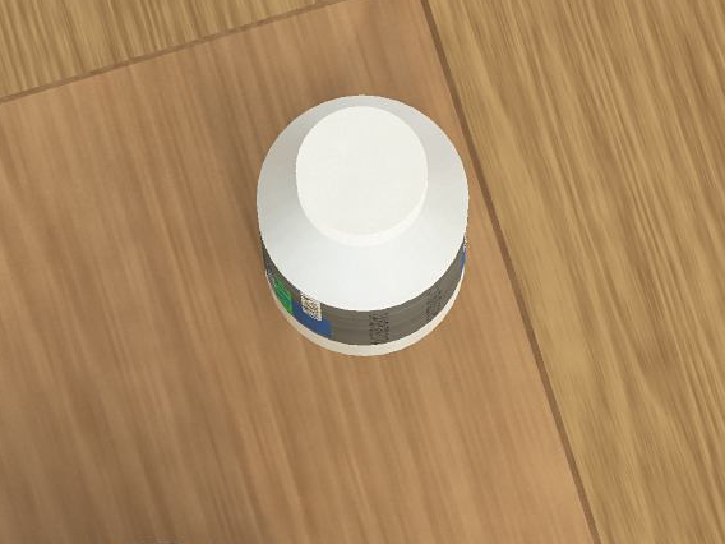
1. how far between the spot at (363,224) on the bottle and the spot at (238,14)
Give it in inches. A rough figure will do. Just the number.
38
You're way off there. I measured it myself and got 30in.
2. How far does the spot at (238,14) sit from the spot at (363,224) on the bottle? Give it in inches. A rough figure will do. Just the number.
30
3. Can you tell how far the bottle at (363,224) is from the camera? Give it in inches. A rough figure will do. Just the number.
35
